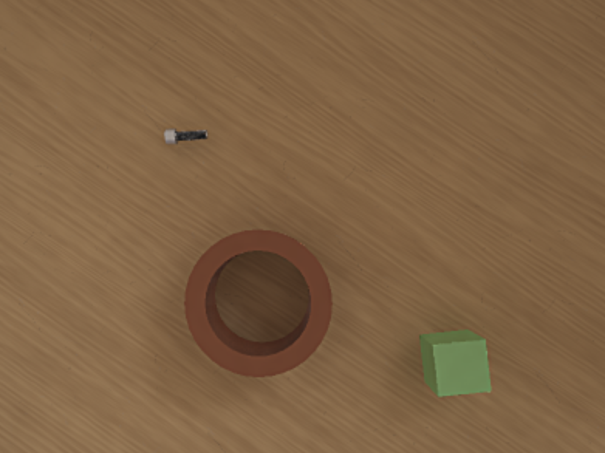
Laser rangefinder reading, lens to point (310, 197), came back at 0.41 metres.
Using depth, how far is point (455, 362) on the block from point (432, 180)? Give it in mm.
143mm
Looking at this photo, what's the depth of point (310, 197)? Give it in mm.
410mm
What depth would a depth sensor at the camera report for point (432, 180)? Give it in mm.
412mm
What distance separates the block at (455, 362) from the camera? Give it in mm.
372mm
